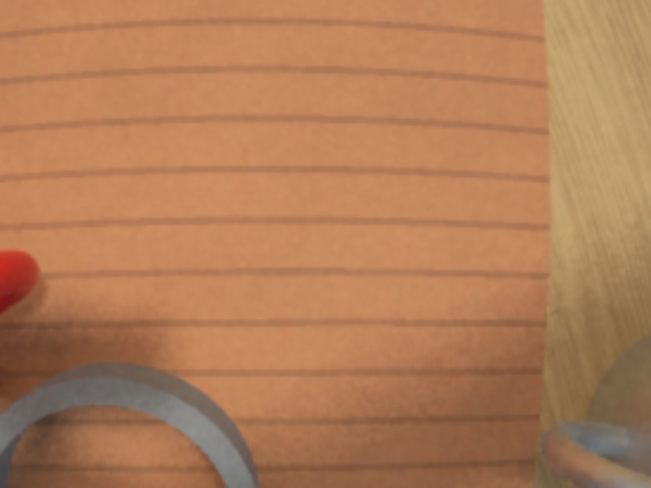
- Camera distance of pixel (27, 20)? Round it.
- 0.2 metres
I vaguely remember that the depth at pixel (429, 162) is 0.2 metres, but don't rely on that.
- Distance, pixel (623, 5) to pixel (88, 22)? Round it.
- 0.18 metres
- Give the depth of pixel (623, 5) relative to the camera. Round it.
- 0.23 metres
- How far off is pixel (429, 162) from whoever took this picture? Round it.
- 0.22 metres
